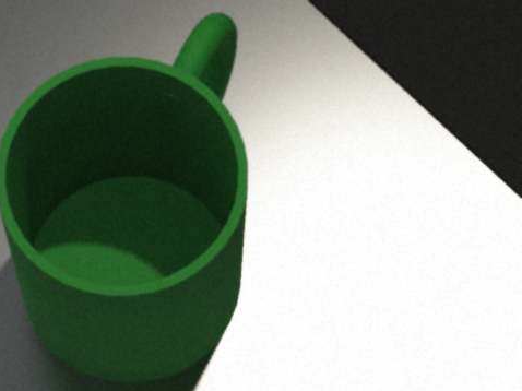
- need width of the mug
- 3in
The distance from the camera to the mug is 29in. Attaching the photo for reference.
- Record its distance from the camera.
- 29in.
